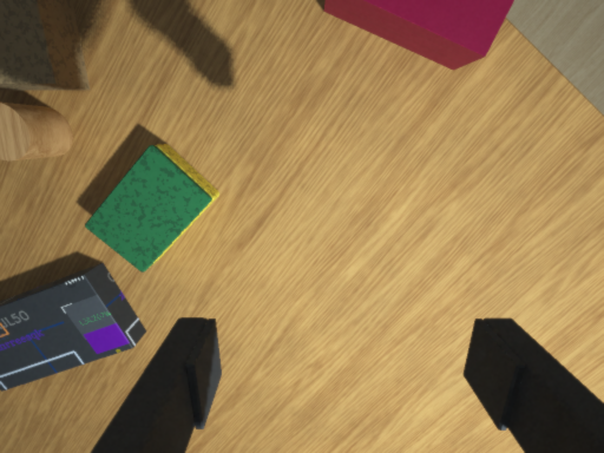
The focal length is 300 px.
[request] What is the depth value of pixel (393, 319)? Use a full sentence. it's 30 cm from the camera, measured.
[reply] The range from the camera to pixel (393, 319) is 30 cm.
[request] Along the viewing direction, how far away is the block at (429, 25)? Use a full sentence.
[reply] Seen from the camera, the block at (429, 25) lies at a depth of 18.4 cm.
